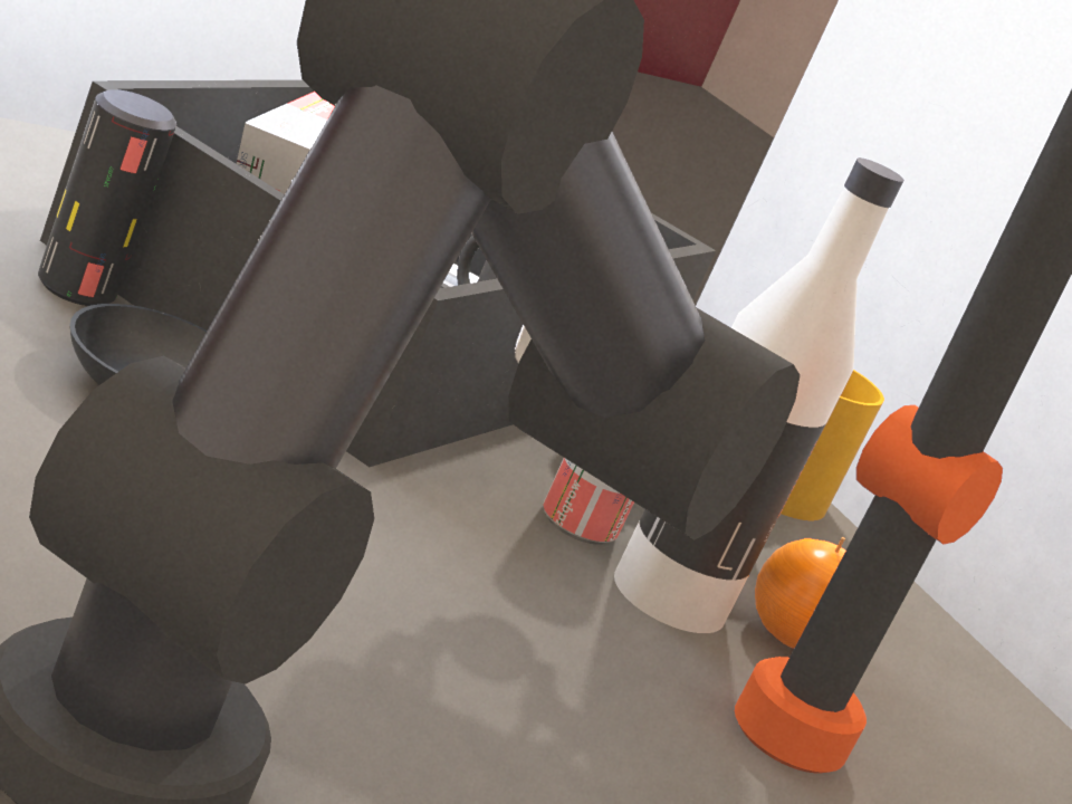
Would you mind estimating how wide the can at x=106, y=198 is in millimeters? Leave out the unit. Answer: 52
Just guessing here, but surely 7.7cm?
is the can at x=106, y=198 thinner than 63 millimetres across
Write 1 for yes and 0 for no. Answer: 1
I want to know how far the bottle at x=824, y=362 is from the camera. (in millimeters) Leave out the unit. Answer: 1163
